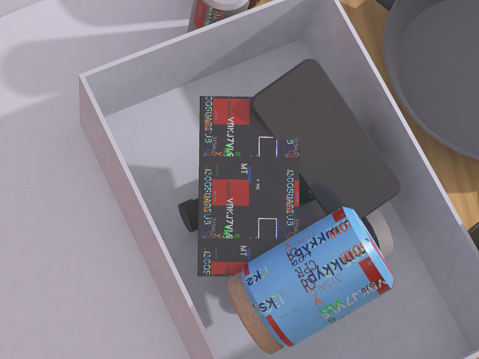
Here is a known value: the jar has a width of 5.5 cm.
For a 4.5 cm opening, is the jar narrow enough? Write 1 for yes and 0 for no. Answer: 0
